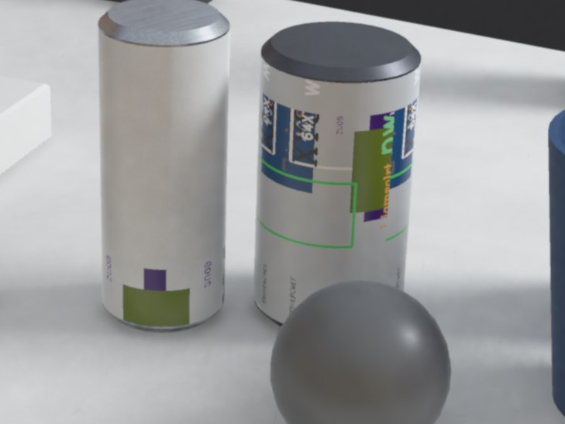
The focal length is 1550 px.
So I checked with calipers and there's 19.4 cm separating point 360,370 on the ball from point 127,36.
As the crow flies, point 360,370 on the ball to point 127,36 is 19.4 cm.
